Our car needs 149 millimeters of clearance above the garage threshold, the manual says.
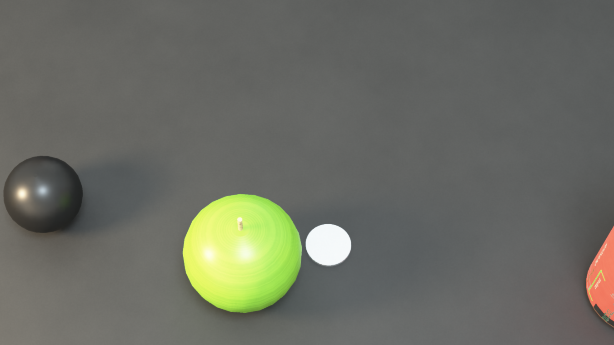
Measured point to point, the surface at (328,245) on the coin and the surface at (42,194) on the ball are 159 millimeters apart.
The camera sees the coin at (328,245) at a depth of 601 millimeters.
